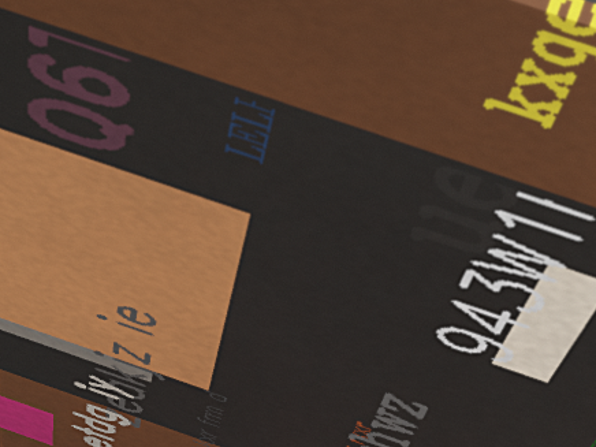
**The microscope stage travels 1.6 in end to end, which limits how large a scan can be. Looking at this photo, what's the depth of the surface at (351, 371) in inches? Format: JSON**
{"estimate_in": 6}

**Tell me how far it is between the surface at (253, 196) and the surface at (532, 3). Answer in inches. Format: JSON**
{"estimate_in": 1.3}

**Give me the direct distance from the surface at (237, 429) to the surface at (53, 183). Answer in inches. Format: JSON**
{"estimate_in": 1.5}

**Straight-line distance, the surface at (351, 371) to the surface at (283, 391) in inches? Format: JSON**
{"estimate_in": 0.4}

